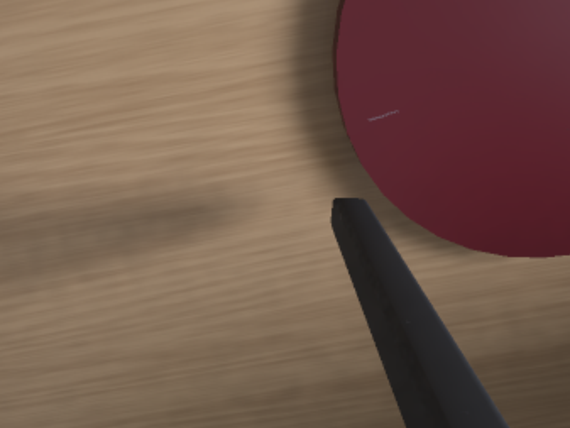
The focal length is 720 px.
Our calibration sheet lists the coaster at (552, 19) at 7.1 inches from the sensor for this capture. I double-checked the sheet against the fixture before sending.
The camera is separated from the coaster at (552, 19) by 7.1 inches.
